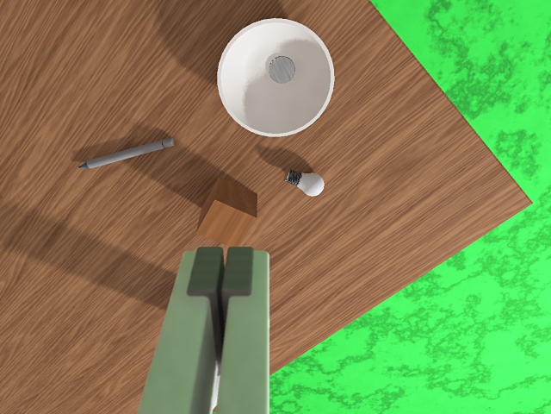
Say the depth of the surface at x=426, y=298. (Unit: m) Approximately 1.743 m.
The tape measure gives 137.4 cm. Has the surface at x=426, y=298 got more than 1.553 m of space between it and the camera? no
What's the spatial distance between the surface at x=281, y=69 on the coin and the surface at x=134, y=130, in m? 0.118 m
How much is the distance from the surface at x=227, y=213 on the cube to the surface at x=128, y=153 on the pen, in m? It comes to 0.087 m.
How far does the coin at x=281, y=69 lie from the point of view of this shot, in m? Depth: 0.27 m.
